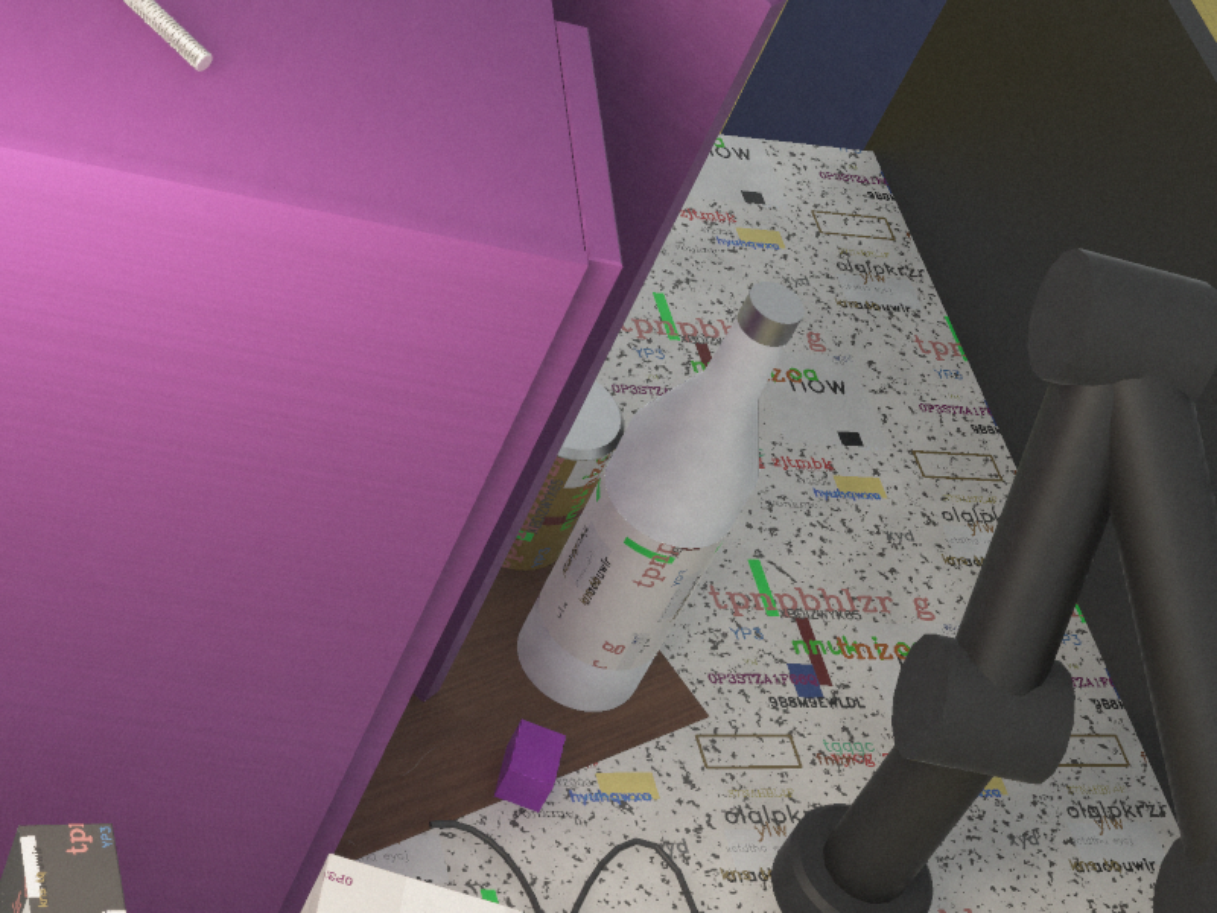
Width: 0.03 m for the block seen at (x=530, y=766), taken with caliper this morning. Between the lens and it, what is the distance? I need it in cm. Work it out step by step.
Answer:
True span ≈ 3.0 cm, as given
Opposite edges: (503, 757), (555, 774)
Span in pixels = √((555 − 503)² + (774 − 757)²) = 55 px
Focal length ≈ 2530 px
Depth = focal length × true span ÷ span in pixels = 2530 × 3.0 ÷ 55 = 138.0 cm
